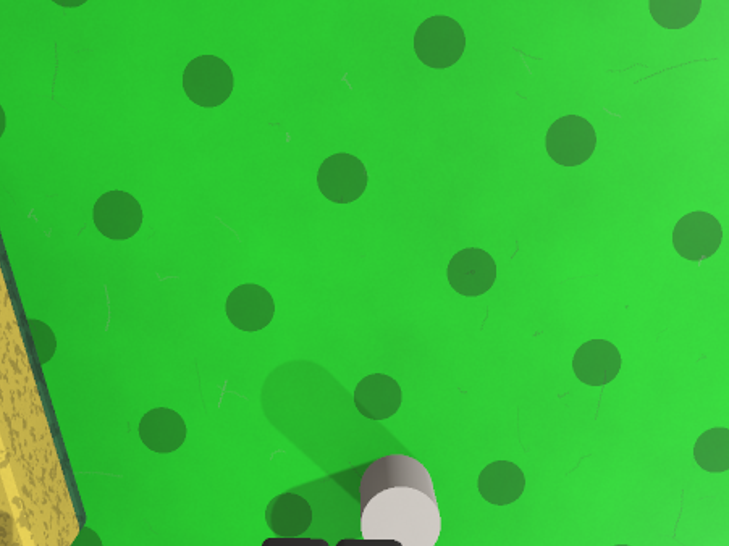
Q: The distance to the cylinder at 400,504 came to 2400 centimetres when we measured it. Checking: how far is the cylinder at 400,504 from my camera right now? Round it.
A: It looks closer to 23 centimetres, so I'd double-check that 2400 centimetres.
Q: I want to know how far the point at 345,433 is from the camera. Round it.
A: 25 centimetres
